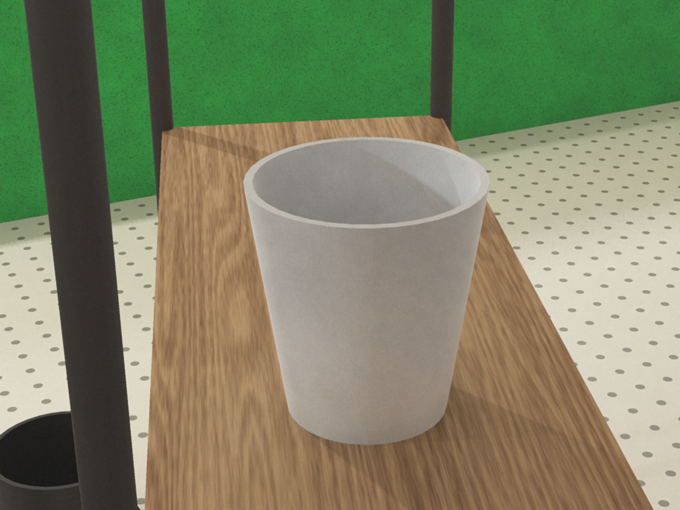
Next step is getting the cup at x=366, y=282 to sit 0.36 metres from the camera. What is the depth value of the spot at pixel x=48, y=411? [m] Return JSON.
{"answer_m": 1.017}
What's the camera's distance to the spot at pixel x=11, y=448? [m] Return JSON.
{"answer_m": 0.841}
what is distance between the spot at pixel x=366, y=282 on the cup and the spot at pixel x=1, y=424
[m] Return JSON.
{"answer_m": 0.651}
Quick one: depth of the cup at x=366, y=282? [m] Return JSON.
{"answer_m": 0.418}
